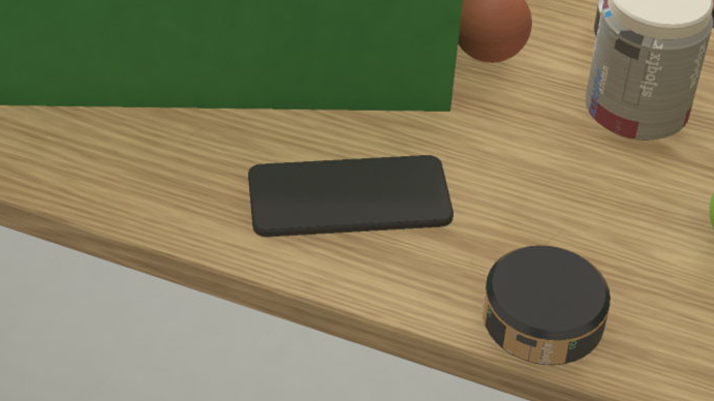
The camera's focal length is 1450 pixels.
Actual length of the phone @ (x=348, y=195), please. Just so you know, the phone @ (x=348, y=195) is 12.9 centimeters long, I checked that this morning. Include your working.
Actual span = 12.9 cm (from the question)
So the length is 12.9 cm.
